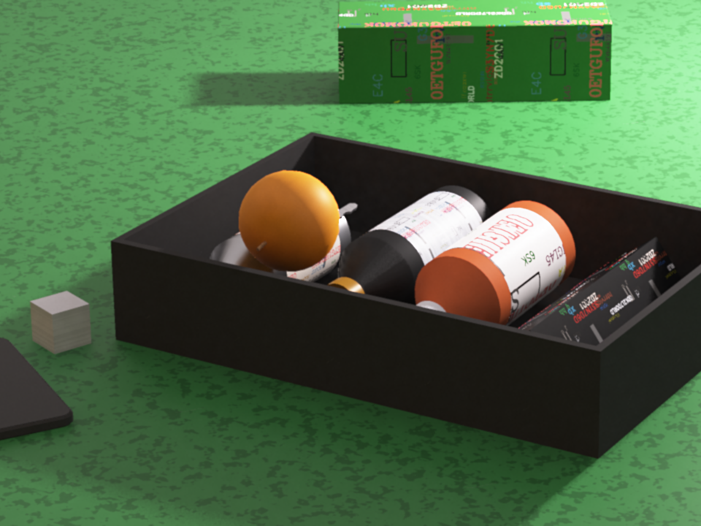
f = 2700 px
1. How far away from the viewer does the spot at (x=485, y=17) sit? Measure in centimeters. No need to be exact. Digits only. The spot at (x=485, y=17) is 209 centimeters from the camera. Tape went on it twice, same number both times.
209
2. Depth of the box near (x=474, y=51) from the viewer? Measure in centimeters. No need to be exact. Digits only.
208
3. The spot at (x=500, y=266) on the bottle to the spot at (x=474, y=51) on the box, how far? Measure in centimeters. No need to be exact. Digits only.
48
